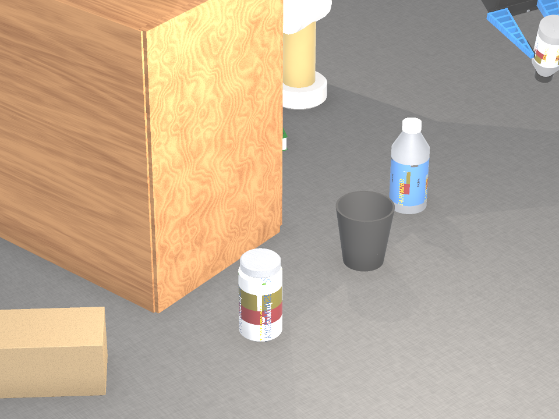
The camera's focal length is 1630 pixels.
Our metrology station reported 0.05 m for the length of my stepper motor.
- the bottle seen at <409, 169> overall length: 0.16 m
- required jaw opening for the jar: 0.06 m
